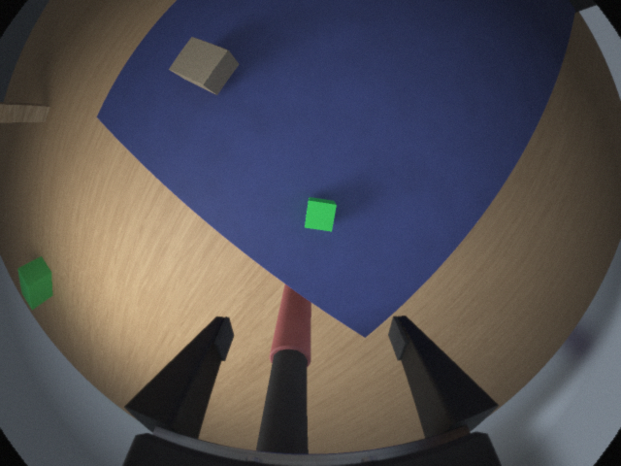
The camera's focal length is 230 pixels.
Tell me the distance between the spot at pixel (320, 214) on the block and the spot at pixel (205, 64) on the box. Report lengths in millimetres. Approximately 289 millimeters.
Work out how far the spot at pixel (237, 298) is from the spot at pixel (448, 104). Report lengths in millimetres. Approximately 1276 millimeters.
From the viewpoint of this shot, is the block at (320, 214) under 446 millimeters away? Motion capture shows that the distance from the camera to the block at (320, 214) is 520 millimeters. No.
